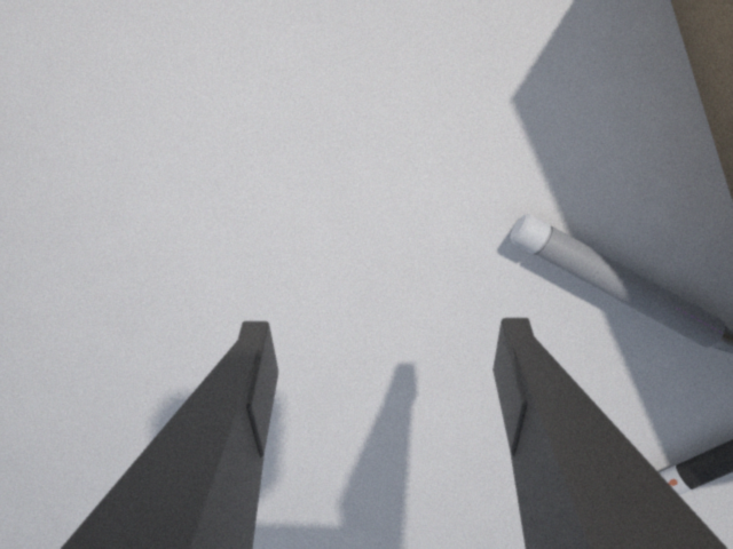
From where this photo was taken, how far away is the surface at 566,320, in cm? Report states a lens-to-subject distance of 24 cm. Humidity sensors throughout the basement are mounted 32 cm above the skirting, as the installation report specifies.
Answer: The answer is 24 cm.
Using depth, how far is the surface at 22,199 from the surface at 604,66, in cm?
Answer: Straight line: 26.3 cm.
